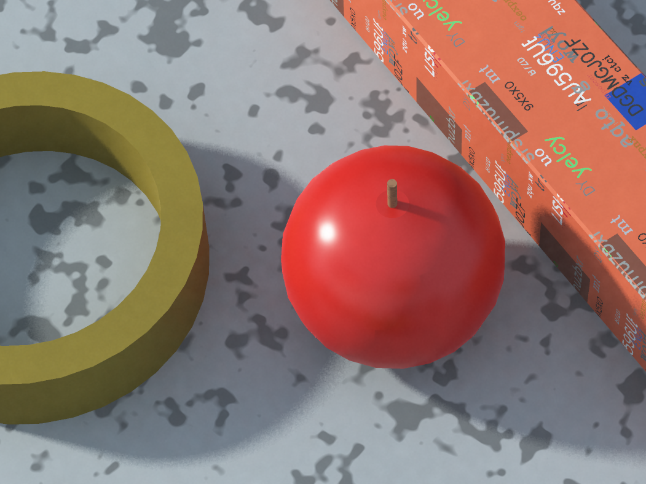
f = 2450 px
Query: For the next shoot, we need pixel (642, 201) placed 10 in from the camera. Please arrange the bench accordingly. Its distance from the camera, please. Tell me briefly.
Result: The distance between the lens and pixel (642, 201) is 25.6 in.
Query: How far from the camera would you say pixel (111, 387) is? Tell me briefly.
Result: Measured from the camera, pixel (111, 387) is 25.9 in away.
